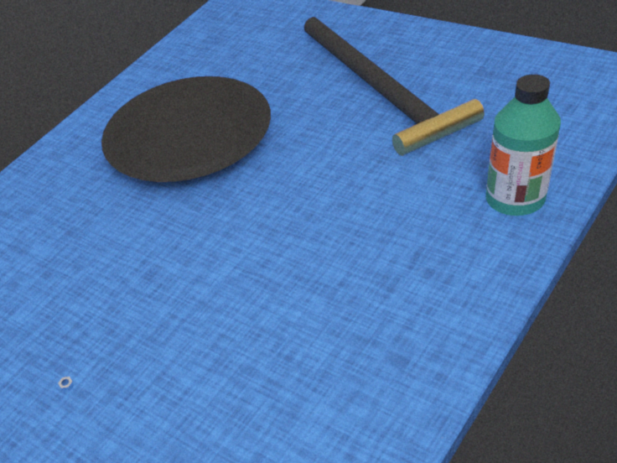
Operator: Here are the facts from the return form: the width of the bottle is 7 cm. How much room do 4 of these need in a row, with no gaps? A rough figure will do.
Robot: 28 cm.
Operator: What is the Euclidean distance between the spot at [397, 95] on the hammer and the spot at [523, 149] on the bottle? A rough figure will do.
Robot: About 28 cm.
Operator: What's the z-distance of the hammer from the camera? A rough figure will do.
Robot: About 109 cm.
